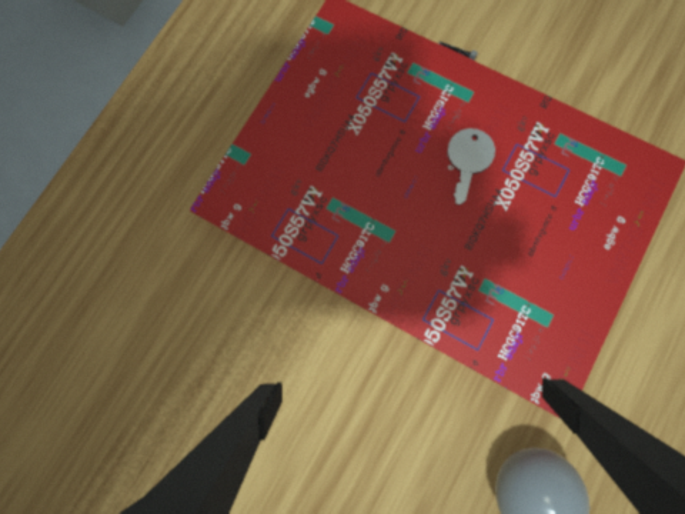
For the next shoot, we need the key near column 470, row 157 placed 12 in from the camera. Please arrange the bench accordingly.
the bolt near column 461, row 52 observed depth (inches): 10
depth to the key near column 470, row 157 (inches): 10
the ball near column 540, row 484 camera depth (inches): 7
